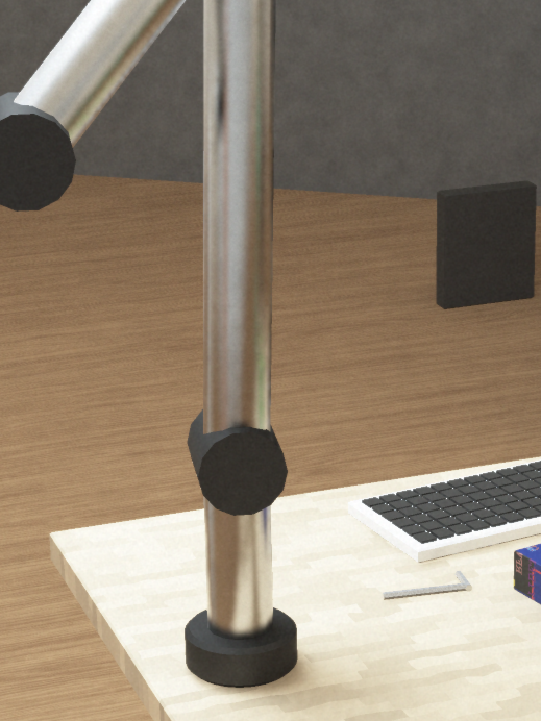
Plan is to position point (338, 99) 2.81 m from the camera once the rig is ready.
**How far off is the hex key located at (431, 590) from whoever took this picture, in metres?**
1.86 m

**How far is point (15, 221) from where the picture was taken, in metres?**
5.6 m

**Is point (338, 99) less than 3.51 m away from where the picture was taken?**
No

